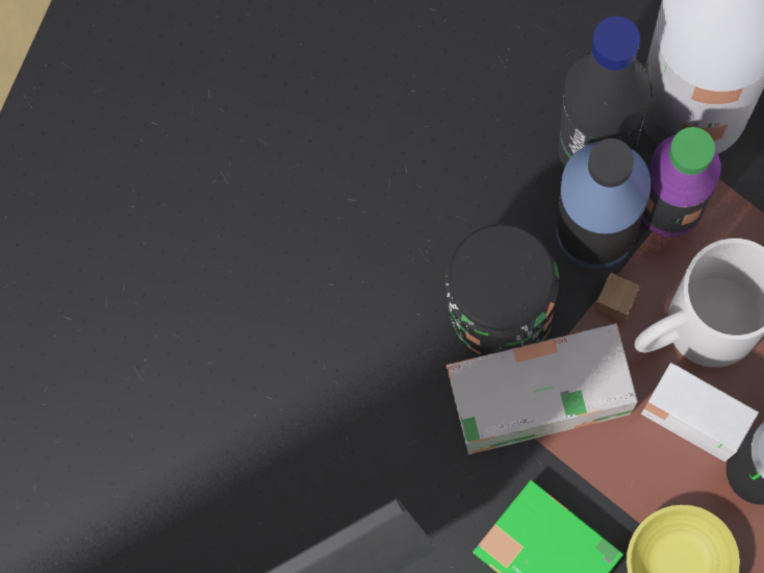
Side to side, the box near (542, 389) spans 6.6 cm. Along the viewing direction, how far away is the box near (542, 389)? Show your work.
Actual size = 6.6 cm, as given
Opposite edges: (532, 344), (554, 432)
Size in pixels = √((554 − 532)² + (432 − 344)²) = 91 px
Focal length ≈ 1580 px
Depth = focal length × actual size ÷ size in pixels = 1580 × 6.6 ÷ 91 = 114.6 cm
